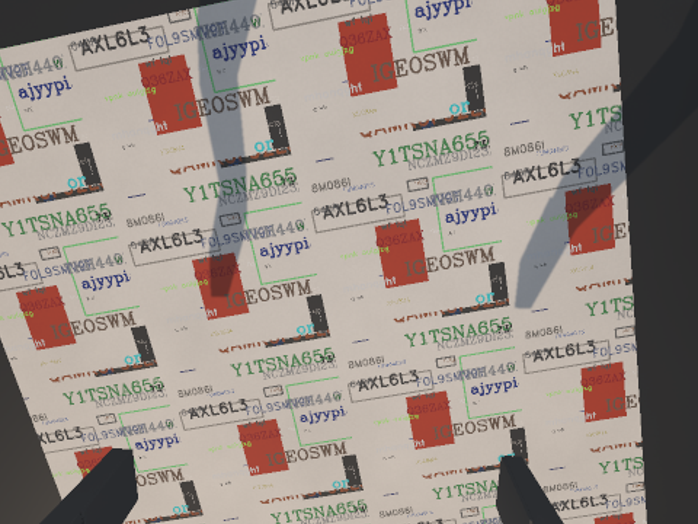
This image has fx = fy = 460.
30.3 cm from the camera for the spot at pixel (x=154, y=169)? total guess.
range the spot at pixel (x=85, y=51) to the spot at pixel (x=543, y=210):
14.6 cm
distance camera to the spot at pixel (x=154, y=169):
14.6 cm
